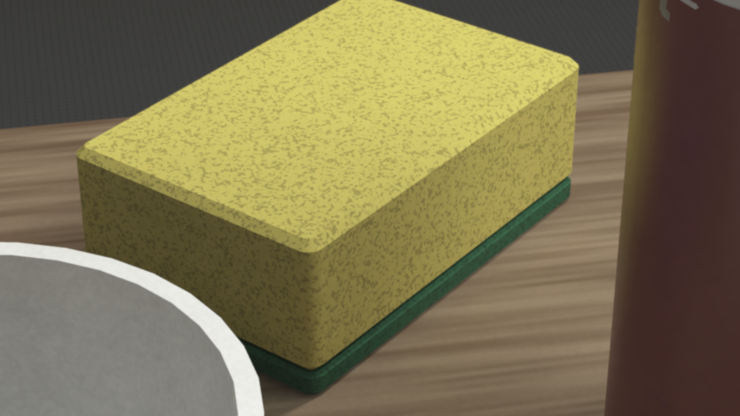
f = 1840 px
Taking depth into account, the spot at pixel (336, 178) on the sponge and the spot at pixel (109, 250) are 58 millimeters apart.
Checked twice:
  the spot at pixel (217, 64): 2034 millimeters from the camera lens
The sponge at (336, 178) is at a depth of 402 millimeters.
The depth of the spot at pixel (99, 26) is 2116 millimeters.
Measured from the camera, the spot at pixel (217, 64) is 2034 millimeters away.
